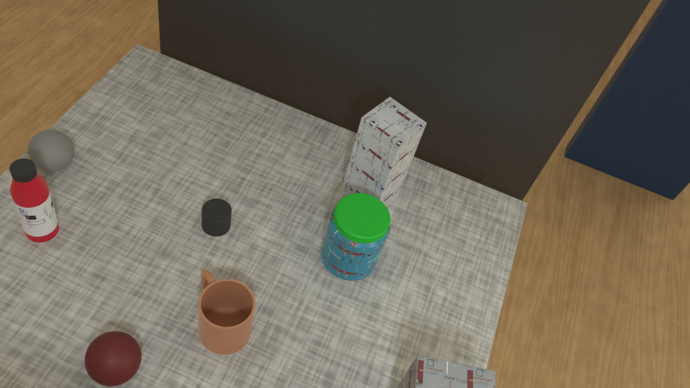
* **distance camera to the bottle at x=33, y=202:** 33.4 in.
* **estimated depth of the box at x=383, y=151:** 37.1 in.
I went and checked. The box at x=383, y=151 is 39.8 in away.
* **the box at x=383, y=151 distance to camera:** 39.8 in.
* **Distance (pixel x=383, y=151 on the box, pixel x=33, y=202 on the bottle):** 20.3 in.
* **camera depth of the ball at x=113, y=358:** 32.5 in.
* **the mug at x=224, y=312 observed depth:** 37.9 in.
